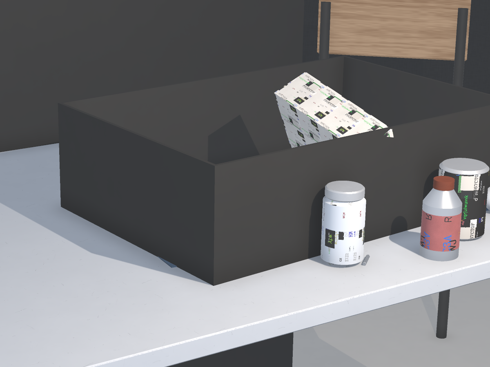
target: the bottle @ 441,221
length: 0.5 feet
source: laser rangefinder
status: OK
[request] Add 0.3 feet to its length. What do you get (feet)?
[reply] 0.8 feet
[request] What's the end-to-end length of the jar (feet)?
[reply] Approximately 0.5 feet
